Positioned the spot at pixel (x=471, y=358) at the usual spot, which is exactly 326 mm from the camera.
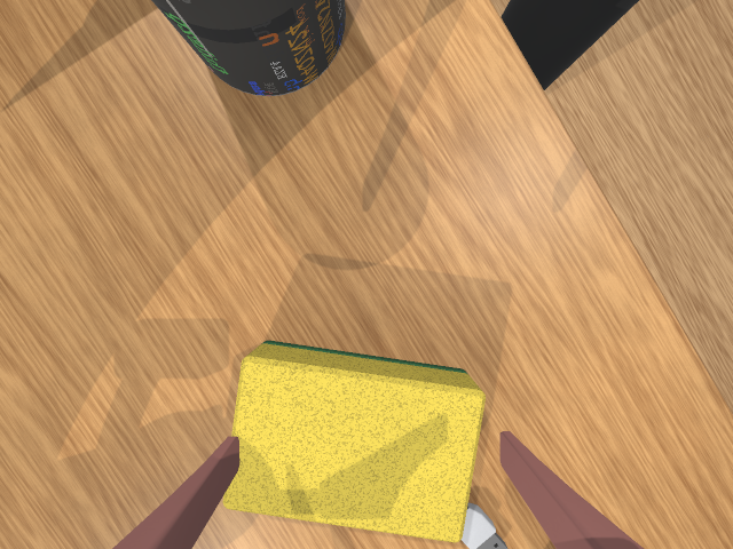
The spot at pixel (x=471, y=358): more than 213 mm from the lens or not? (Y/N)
Y

